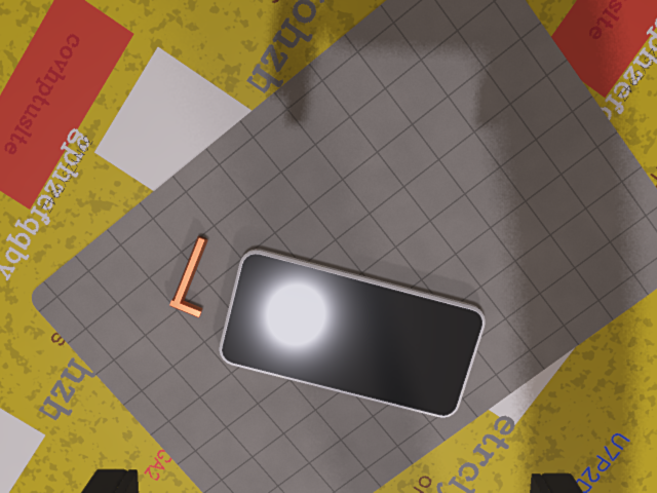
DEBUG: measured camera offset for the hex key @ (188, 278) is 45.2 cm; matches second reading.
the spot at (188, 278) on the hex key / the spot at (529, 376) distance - 25.7 cm.
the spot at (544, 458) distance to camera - 47.8 cm.
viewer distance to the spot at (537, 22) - 42.2 cm.
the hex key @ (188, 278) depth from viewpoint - 45.2 cm.
